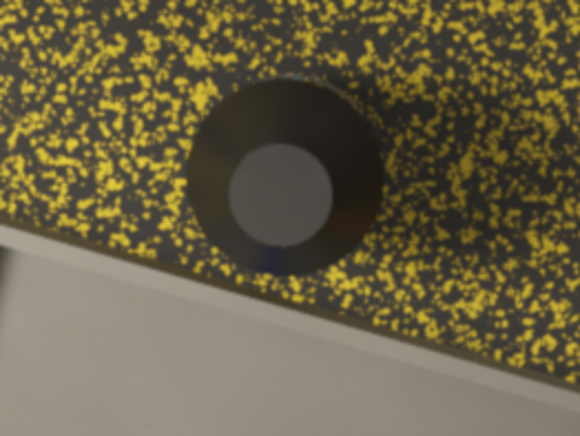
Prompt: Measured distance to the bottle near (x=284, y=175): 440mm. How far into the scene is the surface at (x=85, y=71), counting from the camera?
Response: 614mm

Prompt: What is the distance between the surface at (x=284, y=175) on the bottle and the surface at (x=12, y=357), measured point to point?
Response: 264mm

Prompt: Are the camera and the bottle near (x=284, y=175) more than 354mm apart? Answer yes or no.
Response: Yes

